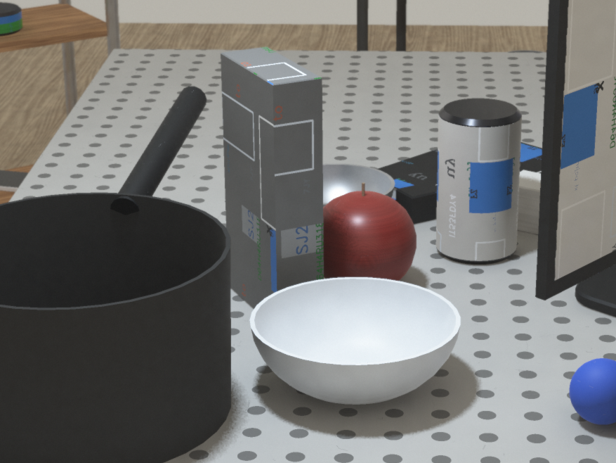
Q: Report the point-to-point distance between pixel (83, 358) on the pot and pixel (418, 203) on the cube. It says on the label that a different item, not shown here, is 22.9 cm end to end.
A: 48.7 cm
